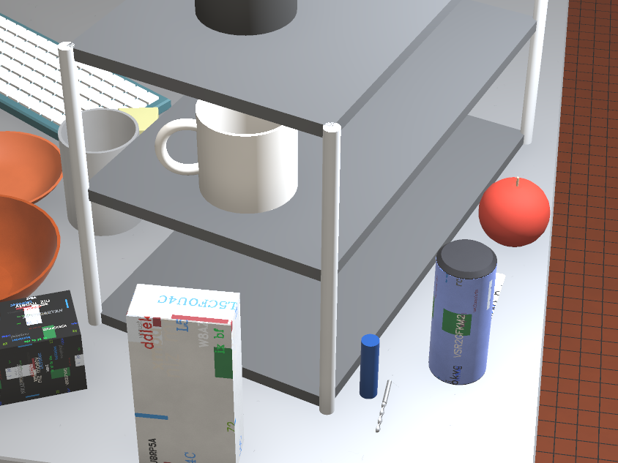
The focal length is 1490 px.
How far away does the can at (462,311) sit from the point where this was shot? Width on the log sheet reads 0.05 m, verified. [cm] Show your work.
True size = 5.0 cm (from the question)
Opposite edges: (432, 310), (491, 314)
Apparent size = √((491 − 432)² + (314 − 310)²) = 59 px
Distance = focal length × true size ÷ apparent size = 1490 × 5.0 ÷ 59 = 126.3 cm
